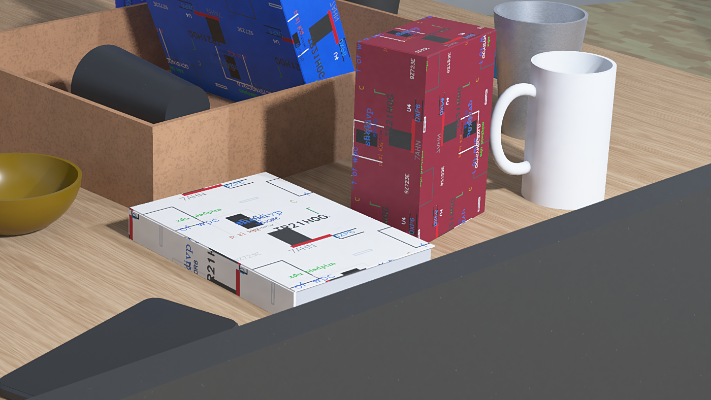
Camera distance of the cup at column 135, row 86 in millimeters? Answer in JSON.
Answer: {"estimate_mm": 1411}
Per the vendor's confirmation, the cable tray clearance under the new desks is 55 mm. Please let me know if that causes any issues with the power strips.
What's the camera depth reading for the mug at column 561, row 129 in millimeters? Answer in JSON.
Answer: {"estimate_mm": 1312}
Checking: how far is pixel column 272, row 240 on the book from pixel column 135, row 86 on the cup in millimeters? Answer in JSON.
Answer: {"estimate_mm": 288}
